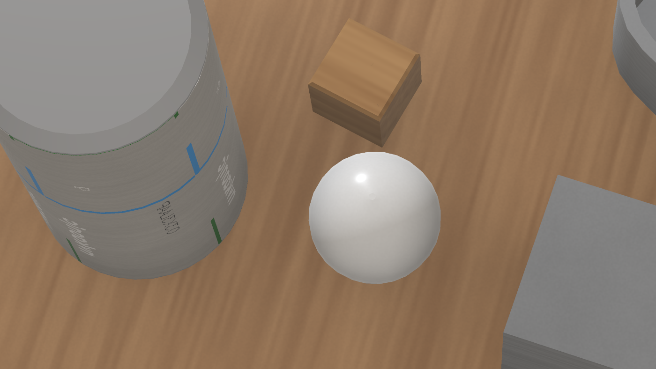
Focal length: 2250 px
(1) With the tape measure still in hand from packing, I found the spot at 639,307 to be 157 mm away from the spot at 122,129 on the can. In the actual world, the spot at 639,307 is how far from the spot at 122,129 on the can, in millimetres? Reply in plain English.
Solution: It comes to 157 mm.
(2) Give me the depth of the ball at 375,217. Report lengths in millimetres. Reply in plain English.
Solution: 657 mm.
